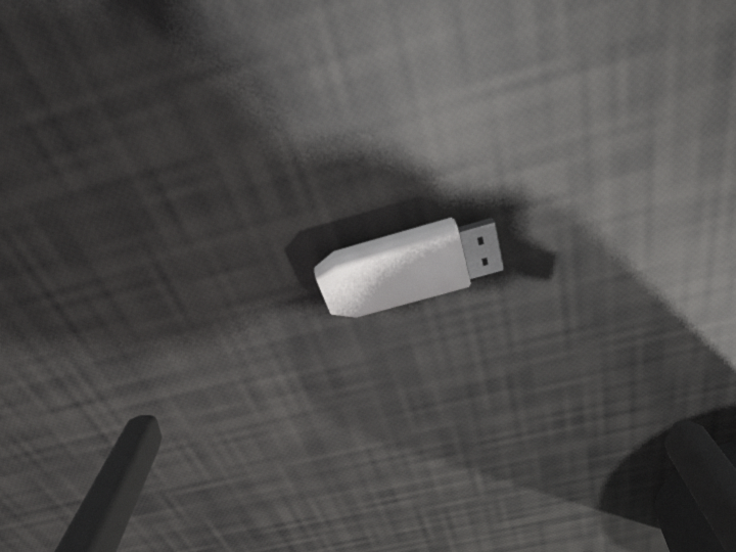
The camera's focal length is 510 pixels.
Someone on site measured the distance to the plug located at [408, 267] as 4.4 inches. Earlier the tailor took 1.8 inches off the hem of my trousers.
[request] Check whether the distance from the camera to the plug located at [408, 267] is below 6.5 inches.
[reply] Yes.
